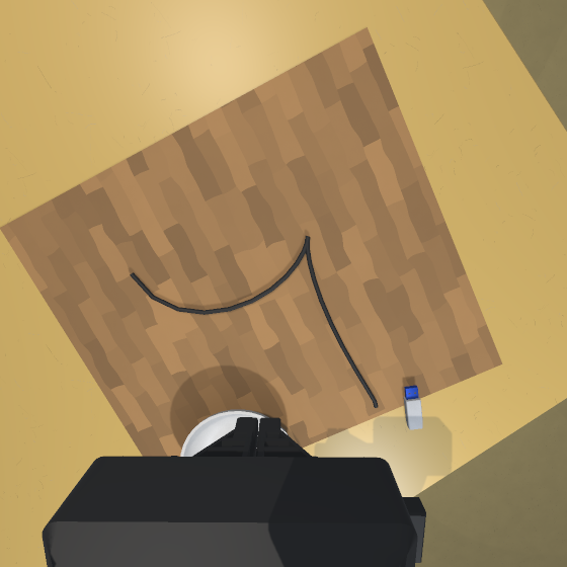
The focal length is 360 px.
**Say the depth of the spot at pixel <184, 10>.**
29.9 cm

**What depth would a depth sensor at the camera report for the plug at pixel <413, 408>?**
35.1 cm

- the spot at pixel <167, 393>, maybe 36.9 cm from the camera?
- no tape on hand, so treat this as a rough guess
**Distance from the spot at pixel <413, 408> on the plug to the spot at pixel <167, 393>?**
24.6 cm

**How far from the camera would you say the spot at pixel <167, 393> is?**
36.6 cm

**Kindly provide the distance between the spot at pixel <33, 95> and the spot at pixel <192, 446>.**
35.3 cm

